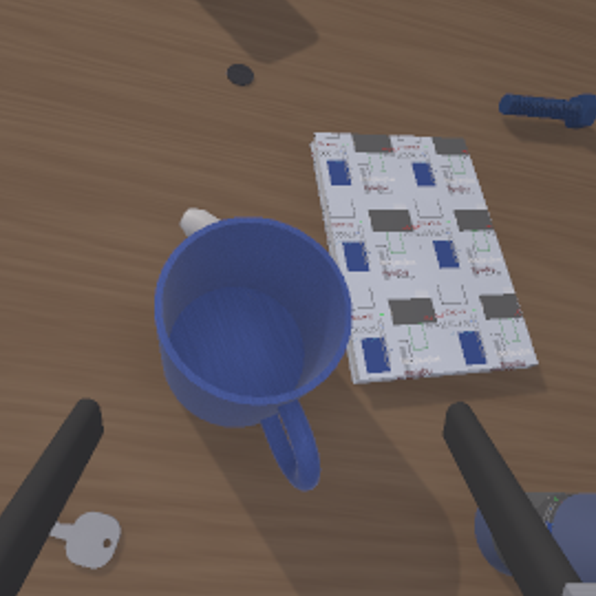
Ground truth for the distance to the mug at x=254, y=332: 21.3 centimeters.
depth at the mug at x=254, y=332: 21.3 centimeters
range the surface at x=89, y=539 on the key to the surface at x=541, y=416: 21.2 centimeters
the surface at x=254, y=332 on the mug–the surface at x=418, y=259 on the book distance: 9.5 centimeters
